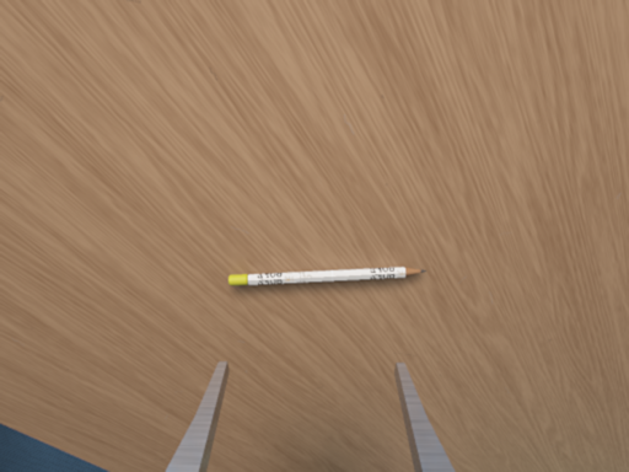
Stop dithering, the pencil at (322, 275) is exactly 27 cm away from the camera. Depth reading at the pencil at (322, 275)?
27 cm

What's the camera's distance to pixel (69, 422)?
roughly 38.2 cm

